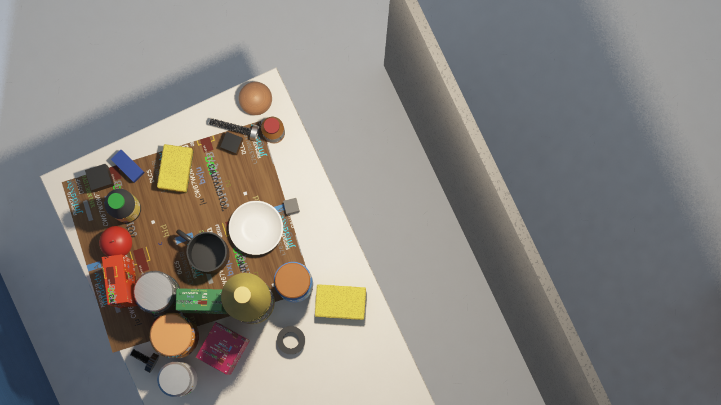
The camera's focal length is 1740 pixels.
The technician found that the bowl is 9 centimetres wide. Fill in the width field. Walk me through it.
Actual size ≈ 9.0 cm (your figure)
There's nothing to calculate: the width is 9.0 cm.
